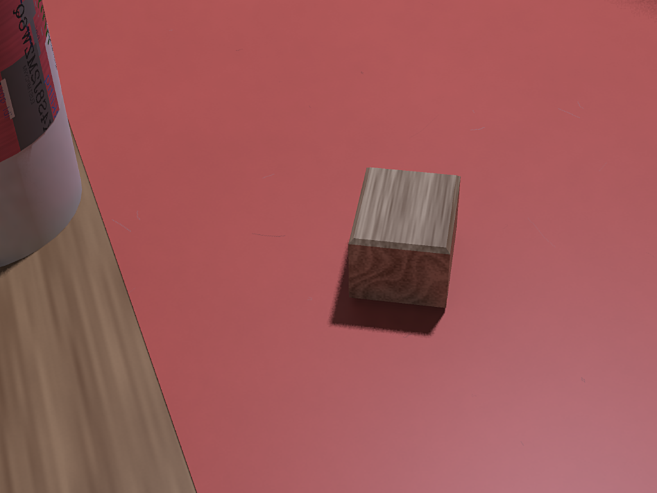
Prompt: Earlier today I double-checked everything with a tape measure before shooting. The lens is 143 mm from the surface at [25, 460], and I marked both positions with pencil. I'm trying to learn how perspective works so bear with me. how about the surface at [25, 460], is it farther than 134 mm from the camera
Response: Yes

